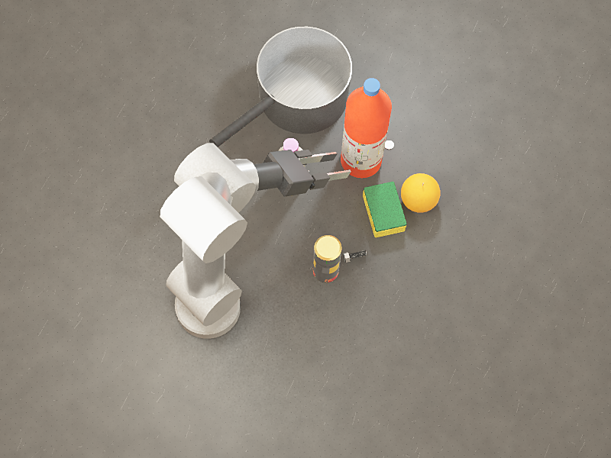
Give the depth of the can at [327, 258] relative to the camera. 2 m.
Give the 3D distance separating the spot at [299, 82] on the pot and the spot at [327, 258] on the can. 0.48 m.
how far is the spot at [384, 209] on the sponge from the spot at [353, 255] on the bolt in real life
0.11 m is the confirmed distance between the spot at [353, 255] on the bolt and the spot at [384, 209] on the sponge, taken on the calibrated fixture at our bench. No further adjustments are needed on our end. 0.11 m.
